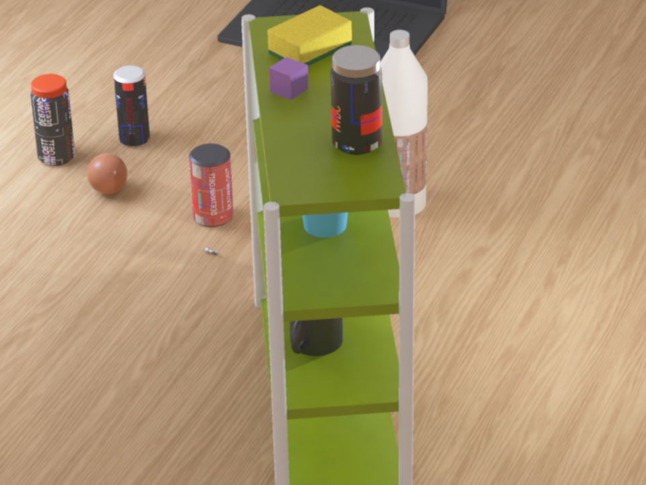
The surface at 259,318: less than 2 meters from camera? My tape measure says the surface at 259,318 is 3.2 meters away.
No
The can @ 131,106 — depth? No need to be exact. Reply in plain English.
3.5 meters from the camera.
